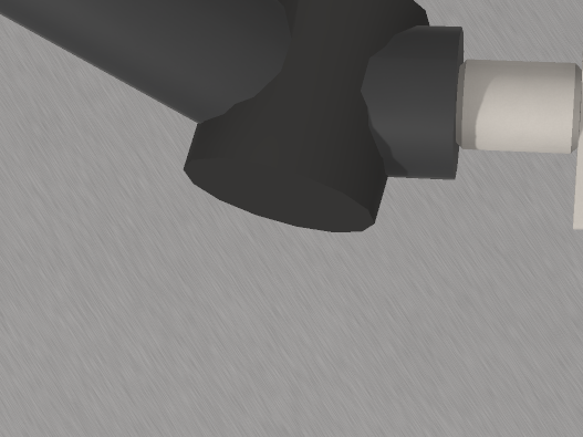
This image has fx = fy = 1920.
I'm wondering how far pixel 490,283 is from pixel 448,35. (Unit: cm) 35.6 centimeters
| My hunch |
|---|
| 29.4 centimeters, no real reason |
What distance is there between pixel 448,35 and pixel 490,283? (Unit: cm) 35.6 centimeters
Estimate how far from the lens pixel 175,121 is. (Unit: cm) 121.9 centimeters
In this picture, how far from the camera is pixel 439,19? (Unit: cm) 124.3 centimeters
